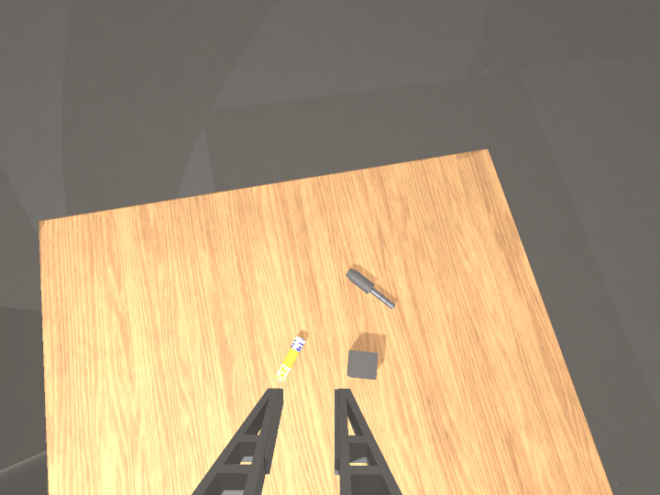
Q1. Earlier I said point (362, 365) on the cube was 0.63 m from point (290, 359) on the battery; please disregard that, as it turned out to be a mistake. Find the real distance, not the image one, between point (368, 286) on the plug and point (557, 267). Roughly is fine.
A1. 0.98 m

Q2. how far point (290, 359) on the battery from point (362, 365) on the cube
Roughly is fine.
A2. 0.07 m

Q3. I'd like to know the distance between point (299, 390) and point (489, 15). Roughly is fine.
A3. 1.54 m

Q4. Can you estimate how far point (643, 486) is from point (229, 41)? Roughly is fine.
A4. 1.77 m

